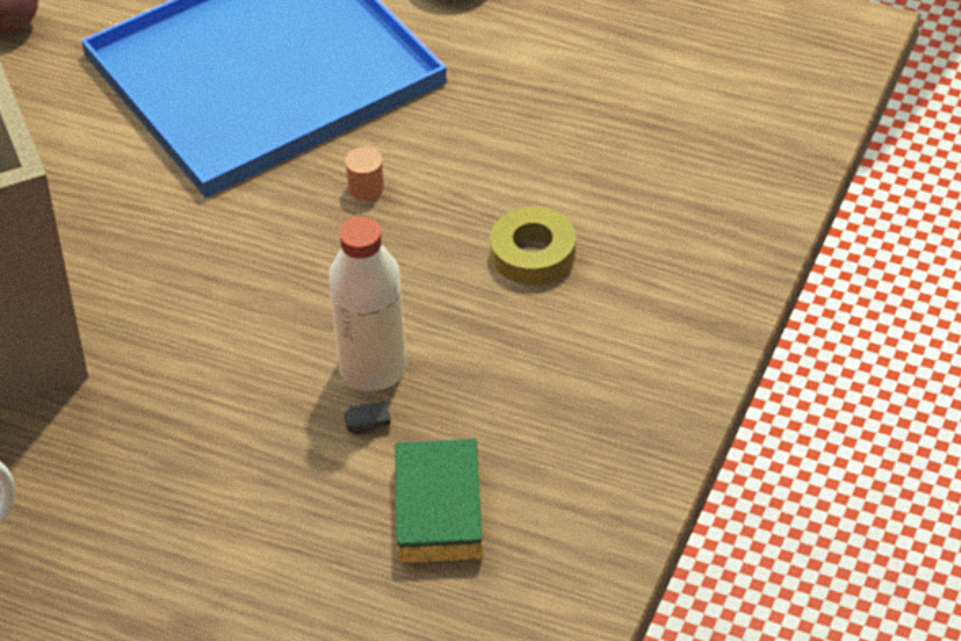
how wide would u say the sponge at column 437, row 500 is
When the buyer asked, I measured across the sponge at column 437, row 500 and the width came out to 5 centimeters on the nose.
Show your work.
Physical span = 5.0 cm (as stated)
There's nothing to calculate: the width is 5.0 cm.
